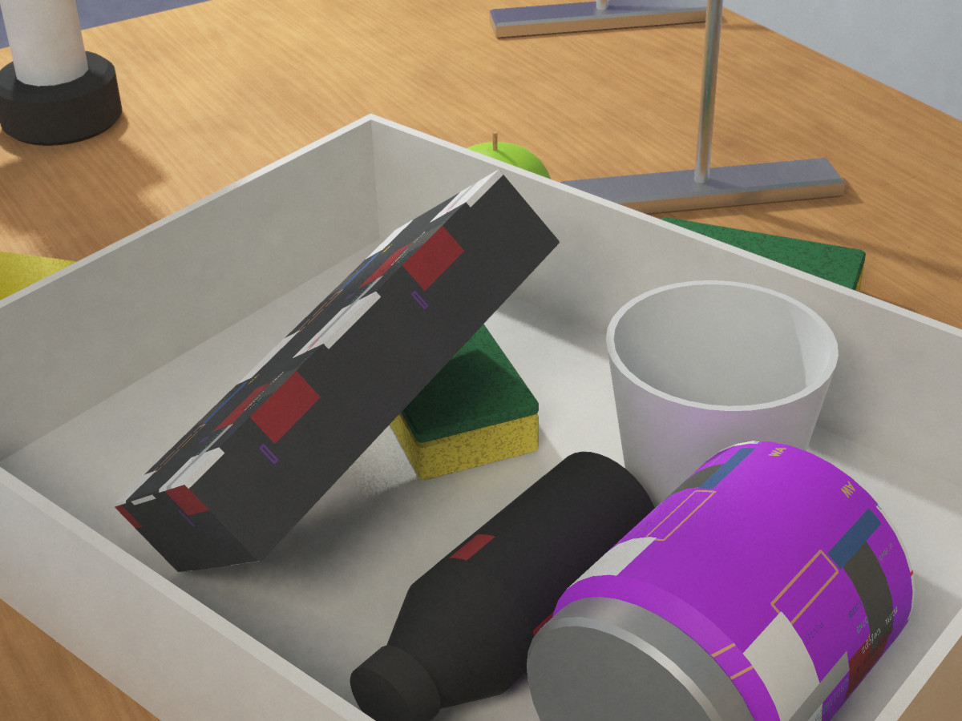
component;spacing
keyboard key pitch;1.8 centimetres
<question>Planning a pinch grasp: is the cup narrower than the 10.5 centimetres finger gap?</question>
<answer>Yes.</answer>
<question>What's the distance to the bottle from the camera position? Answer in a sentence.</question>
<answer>Along the camera's viewing axis, the bottle is 49.4 centimetres out.</answer>
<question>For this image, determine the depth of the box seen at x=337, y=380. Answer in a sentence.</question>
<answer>The box seen at x=337, y=380 is at a depth of 51.5 centimetres.</answer>
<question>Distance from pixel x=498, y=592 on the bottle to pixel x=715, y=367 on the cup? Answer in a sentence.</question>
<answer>Measured in 3D, the distance from pixel x=715, y=367 on the cup to pixel x=498, y=592 on the bottle is 15.7 centimetres.</answer>
